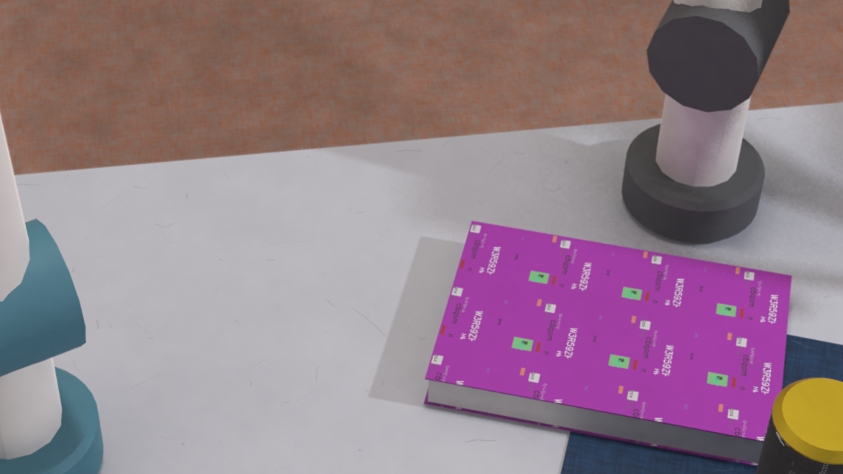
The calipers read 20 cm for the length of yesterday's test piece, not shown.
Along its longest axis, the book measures 19.8 cm.
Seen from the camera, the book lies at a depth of 98.8 cm.
